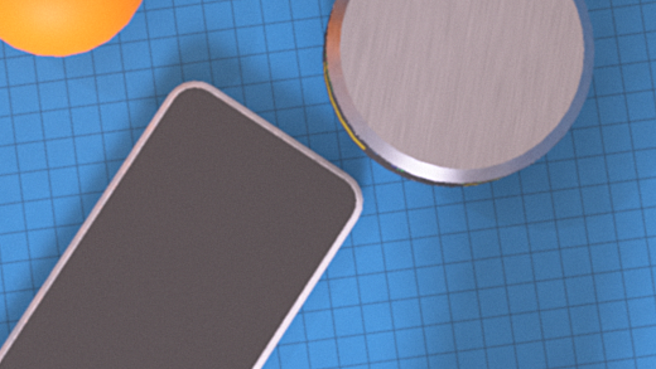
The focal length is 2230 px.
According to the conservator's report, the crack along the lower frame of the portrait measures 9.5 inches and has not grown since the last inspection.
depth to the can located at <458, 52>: 27.7 inches.
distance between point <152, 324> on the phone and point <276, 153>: 2.7 inches.
